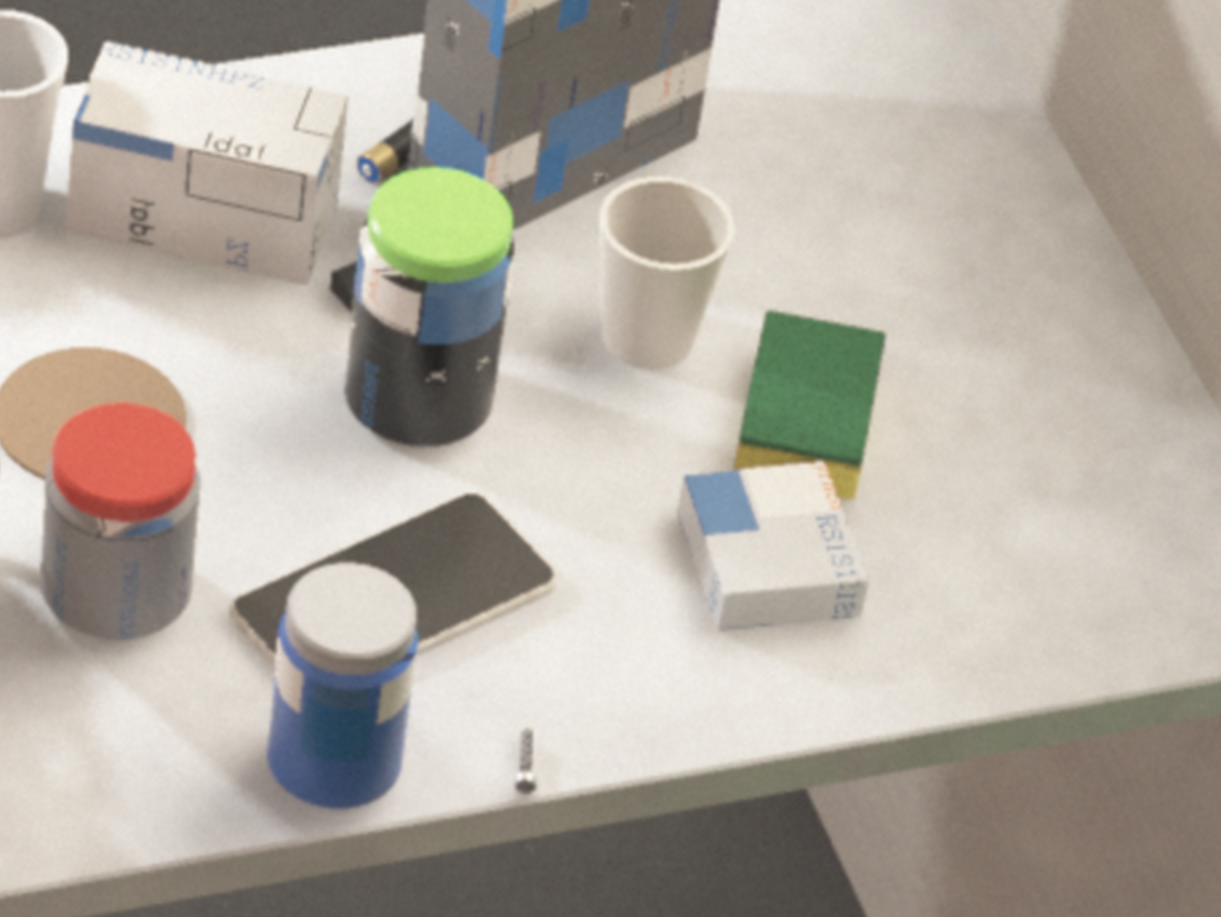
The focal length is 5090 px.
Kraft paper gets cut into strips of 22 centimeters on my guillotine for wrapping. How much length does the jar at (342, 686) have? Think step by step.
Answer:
Distance ≈ 240.3 cm
Edge pixels: (331, 807), (355, 566)
Span in pixels = √((355 − 331)² + (807 − 566)²) = 242 px
Actual span = distance × span in pixels ÷ focal length = 240.3 × 242 ÷ 5090 = 11.4 cm
